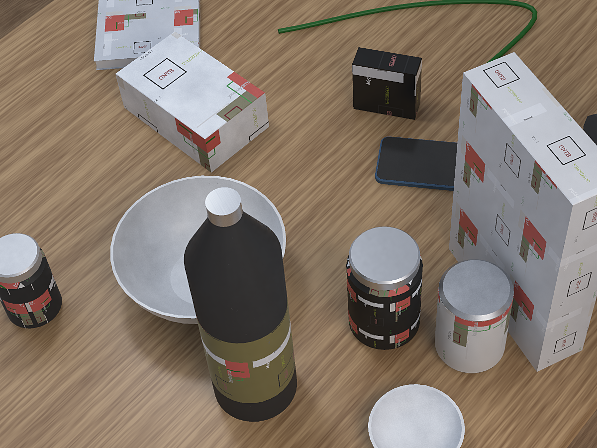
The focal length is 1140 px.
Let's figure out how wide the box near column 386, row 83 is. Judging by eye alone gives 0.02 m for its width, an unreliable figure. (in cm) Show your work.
Distance from the camera: about 138.3 cm
Edges: (353, 77), (420, 89)
Size in the image = sqrt((420 - 353)^2 + (89 - 77)^2) = 68 px
Actual size = distance from the camera * size in the image / focal length = 138.3 * 68 / 1140 = 8.2 cm
